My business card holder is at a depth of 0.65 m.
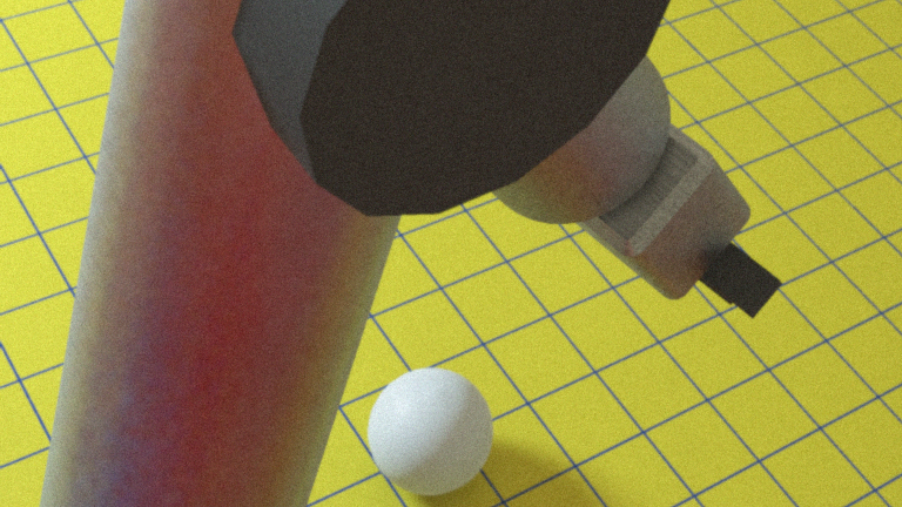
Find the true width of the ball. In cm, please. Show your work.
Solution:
Depth ≈ 88.4 cm
Endpoints: (369, 431), (492, 431)
Size in pixels = 492 - 369 = 123 px
Focal length ≈ 1560 px
Real size = depth · size in pixels / focal length = 88.4 · 123 / 1560 = 7.0 cm
